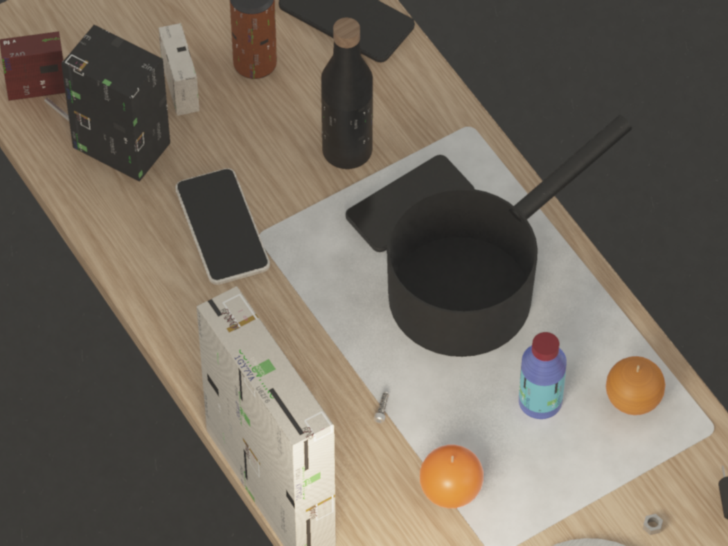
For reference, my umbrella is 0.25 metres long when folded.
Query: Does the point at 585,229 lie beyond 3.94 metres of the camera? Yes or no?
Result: Yes.
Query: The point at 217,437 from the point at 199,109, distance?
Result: Around 0.47 metres.
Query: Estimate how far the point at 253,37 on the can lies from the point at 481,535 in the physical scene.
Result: Around 0.68 metres.
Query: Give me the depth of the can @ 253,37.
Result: Around 3.58 metres.
